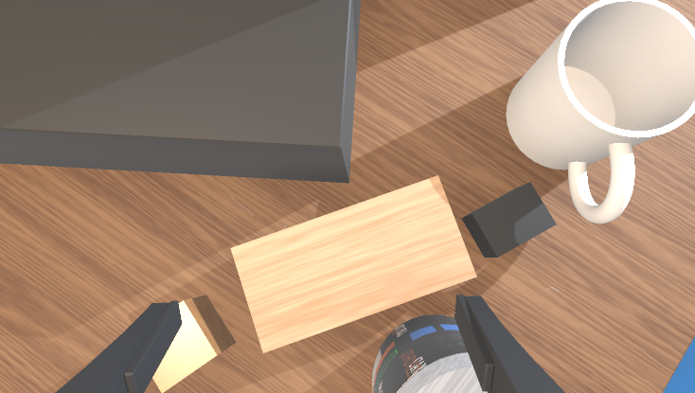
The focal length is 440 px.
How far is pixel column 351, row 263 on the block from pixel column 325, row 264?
approx. 0.014 meters
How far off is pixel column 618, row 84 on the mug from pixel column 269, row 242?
approx. 0.226 meters
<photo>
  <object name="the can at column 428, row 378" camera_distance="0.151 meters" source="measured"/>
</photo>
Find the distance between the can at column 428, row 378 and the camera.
0.151 meters
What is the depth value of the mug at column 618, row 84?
approx. 0.255 meters
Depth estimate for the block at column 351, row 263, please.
approx. 0.225 meters
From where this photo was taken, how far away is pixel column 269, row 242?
approx. 0.228 meters
